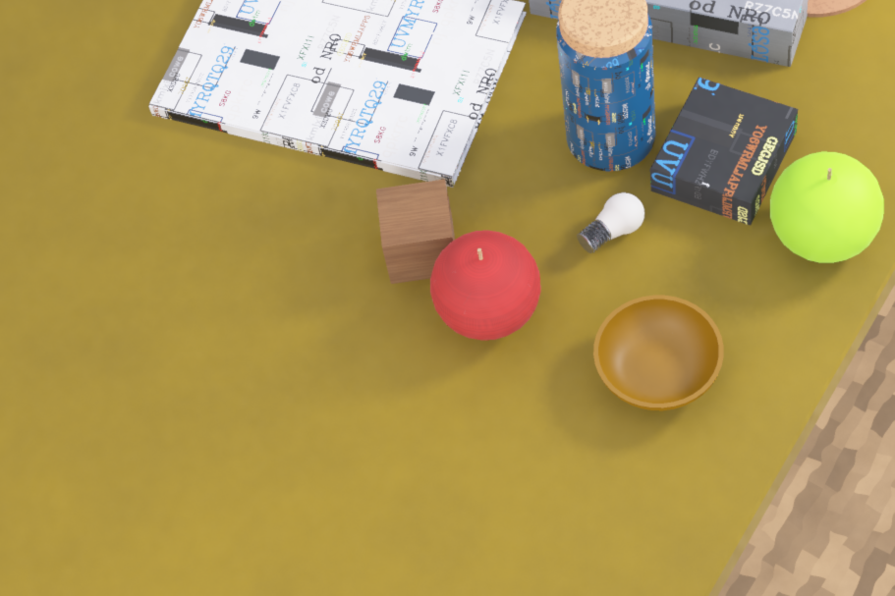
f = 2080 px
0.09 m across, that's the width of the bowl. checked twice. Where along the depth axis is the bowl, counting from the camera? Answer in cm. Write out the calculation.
Actual size = 9.0 cm, as given
Opposite edges: (593, 352), (723, 352)
Size in pixels = 723 - 593 = 130 px
Distance = focal length × actual size / size in pixels = 2080 × 9.0 / 130 = 144.0 cm
